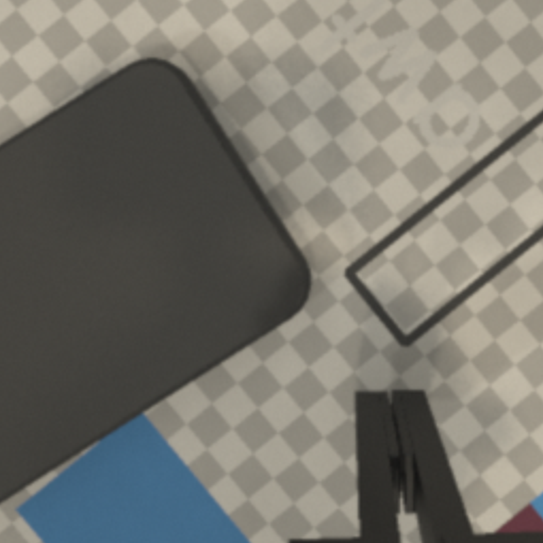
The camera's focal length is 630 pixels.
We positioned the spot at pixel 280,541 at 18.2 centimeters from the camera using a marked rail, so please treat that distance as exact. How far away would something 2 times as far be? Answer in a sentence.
That comes to 36.4 centimeters.
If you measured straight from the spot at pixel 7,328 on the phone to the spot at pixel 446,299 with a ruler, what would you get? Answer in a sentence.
I get 11.2 centimeters.
